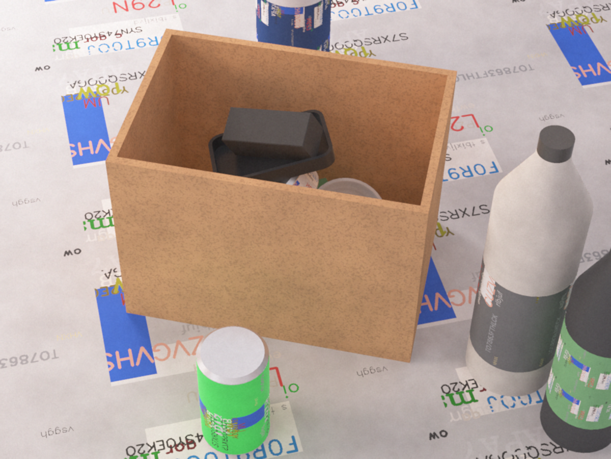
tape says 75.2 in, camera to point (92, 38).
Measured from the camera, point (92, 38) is 75.2 in away.
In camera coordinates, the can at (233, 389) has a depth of 52.1 in.
